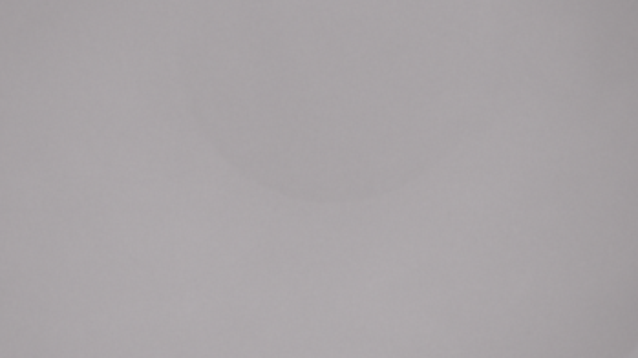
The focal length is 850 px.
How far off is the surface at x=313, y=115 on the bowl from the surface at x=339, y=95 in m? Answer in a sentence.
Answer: A string stretched from the surface at x=313, y=115 on the bowl to the surface at x=339, y=95 would measure 0.008 metres.
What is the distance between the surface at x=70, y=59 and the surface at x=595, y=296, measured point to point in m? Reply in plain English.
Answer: Straight-line distance, the surface at x=70, y=59 to the surface at x=595, y=296: 0.138 metres.
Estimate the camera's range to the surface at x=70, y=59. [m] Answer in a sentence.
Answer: Seen from the camera, the surface at x=70, y=59 lies at a depth of 0.219 metres.
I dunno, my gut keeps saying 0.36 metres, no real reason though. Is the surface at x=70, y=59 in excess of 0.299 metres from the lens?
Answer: no
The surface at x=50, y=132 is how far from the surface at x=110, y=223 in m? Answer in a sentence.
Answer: The Euclidean distance from the surface at x=110, y=223 to the surface at x=50, y=132 measures 0.027 metres.
